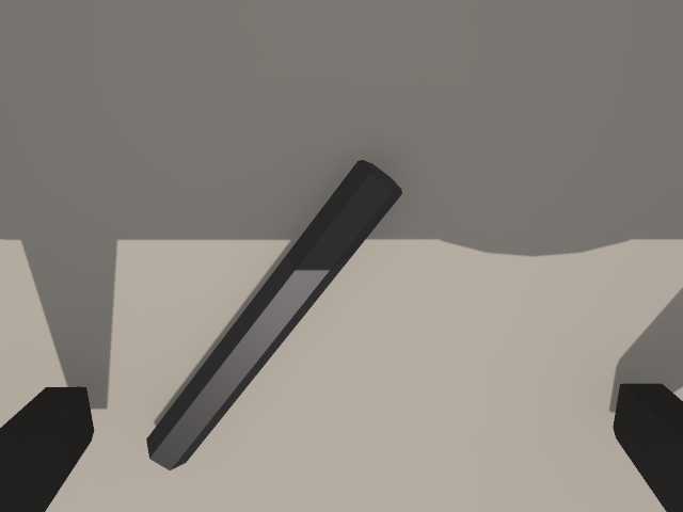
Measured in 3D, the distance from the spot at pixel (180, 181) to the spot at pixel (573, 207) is 7 centimeters.
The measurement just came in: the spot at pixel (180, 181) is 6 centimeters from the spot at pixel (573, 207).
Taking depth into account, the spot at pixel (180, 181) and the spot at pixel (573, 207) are 6 centimeters apart.
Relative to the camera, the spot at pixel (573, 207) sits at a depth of 9 centimeters.
